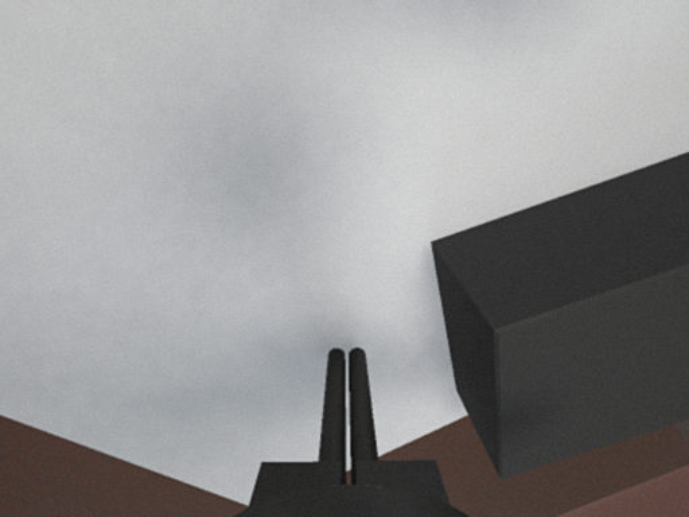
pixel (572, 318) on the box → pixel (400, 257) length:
1.9 in.
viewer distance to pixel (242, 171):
3.4 in.
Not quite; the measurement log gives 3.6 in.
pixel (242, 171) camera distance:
3.6 in.
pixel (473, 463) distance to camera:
88.5 in.
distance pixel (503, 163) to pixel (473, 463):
105.5 in.
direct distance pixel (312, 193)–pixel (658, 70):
4.1 in.
